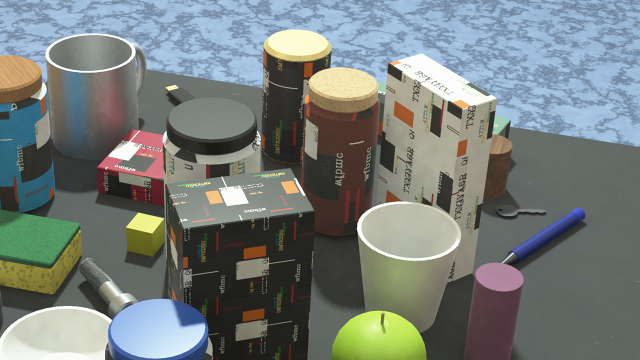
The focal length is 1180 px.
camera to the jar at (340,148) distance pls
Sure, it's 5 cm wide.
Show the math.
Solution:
Physical size ≈ 5.0 cm (from the question)
Edge pixels: (302, 150), (375, 154)
Size in pixels = sqrt((375 - 302)^2 + (154 - 150)^2) = 73 px
Depth = focal length * physical size / size in pixels = 1180 * 5.0 / 73 = 80.8 cm
